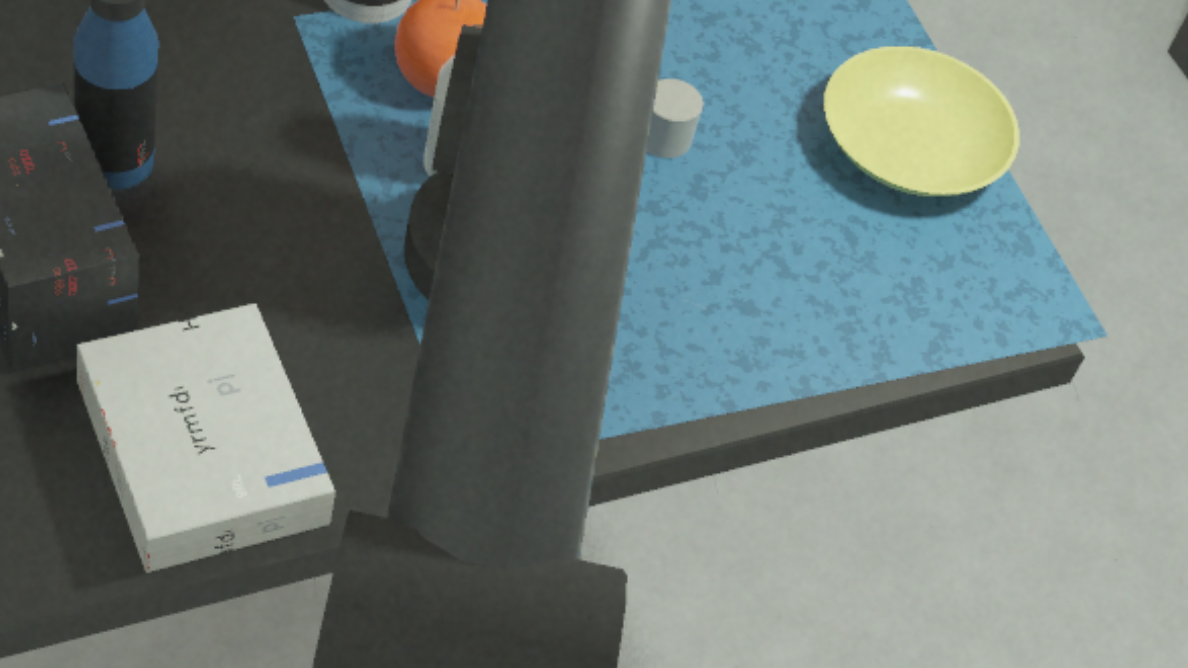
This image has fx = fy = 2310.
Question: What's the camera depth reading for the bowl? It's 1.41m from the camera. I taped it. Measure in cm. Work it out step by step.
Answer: Distance from the camera = 141.0 cm (your figure)
No estimate is needed, so the answer is 141.0 cm.
